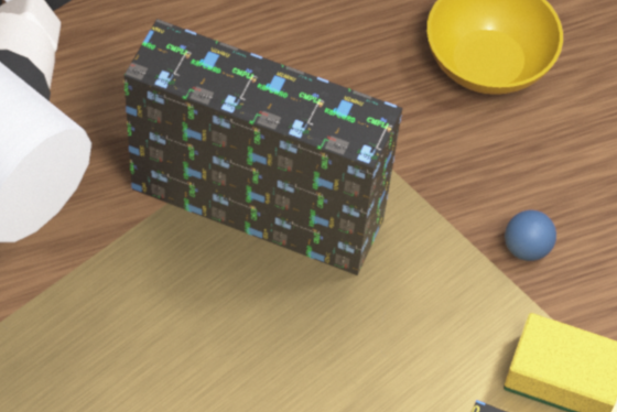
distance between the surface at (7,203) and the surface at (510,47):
0.6 m
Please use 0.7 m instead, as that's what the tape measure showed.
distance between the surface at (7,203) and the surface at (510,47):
0.7 m
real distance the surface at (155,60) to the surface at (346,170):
0.2 m
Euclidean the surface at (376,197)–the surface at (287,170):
0.1 m
